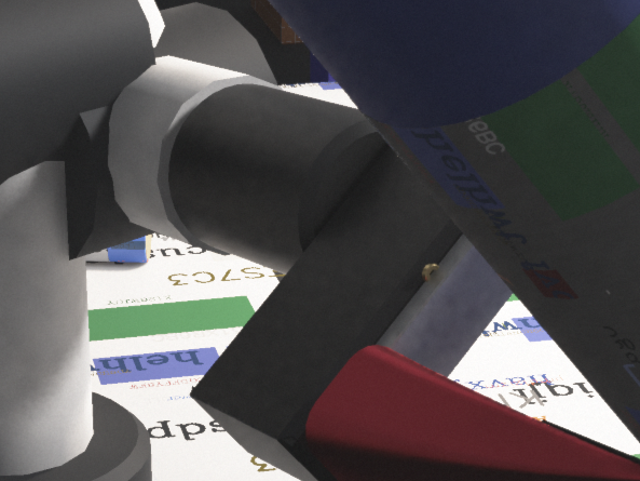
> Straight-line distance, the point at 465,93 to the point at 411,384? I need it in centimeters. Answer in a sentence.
That's roughly 14.3cm.
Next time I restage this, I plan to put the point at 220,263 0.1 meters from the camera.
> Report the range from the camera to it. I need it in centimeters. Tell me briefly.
About 90.9cm from the camera.
